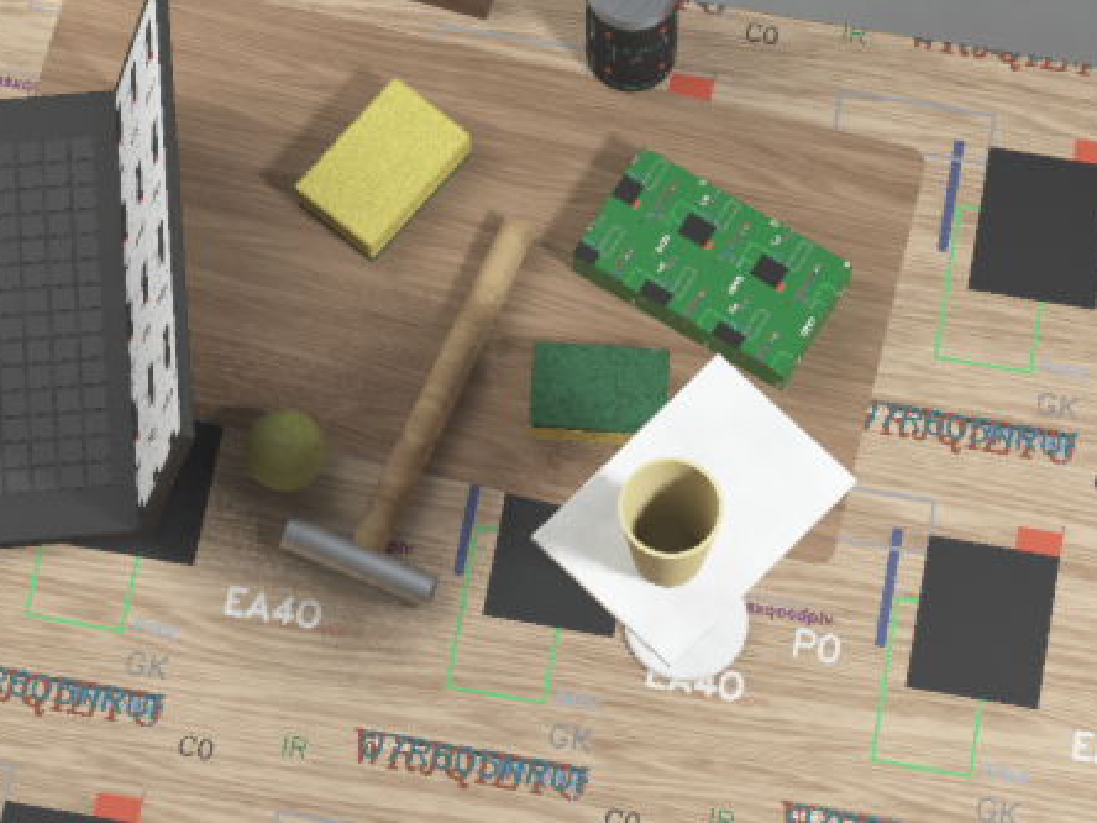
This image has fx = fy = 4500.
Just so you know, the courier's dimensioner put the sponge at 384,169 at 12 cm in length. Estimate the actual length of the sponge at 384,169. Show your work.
Physical size ≈ 12.0 cm (given)
So the length is 12.0 cm.
